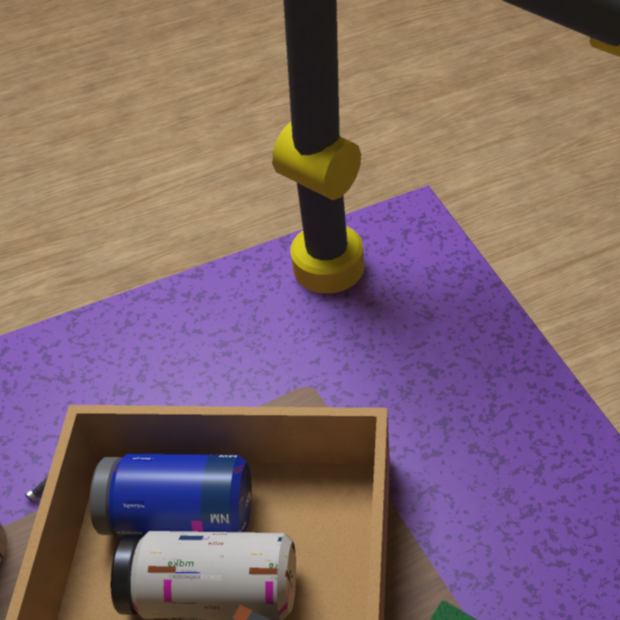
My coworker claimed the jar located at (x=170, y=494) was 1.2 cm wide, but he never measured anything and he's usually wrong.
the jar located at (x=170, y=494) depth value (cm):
76.5
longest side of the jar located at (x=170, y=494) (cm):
12.3
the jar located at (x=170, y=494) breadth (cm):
5.8
